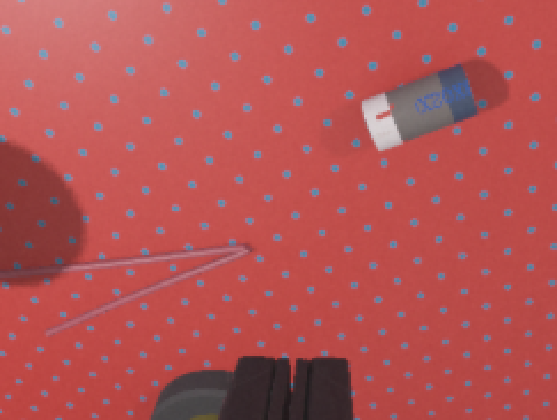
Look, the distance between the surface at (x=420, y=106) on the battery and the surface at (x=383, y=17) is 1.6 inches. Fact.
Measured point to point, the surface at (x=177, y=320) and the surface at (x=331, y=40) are 7 inches apart.
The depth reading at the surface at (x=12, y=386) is 14.6 inches.
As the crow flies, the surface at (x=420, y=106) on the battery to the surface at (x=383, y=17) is 1.6 inches.
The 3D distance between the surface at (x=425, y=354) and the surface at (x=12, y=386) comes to 9.8 inches.
